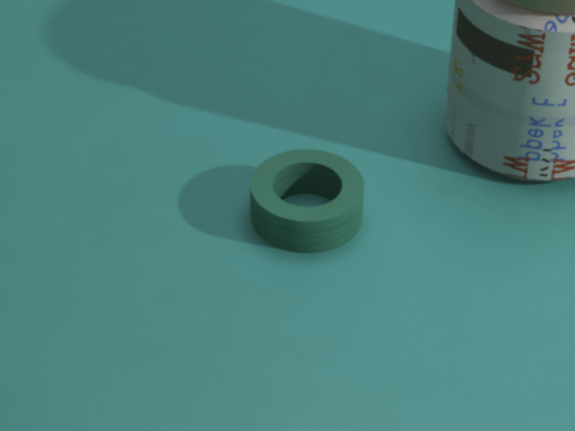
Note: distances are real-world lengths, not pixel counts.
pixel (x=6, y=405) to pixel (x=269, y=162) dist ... 6.8 inches.
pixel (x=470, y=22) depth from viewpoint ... 29.9 inches.
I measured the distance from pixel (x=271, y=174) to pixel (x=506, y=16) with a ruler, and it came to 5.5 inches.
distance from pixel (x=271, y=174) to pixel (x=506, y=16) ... 5.5 inches.
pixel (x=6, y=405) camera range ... 29.4 inches.
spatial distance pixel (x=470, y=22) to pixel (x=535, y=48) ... 1.5 inches.
